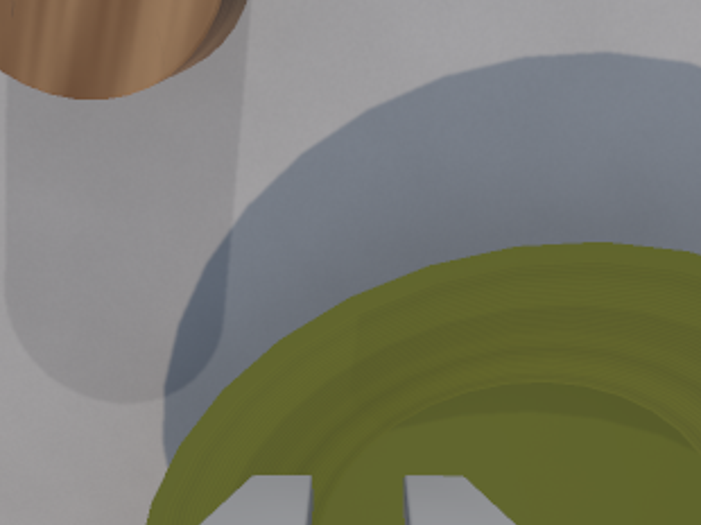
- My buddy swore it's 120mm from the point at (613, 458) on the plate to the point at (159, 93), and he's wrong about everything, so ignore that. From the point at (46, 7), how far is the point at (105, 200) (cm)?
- About 4.4 centimetres.
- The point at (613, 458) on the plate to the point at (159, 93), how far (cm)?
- About 11.3 centimetres.
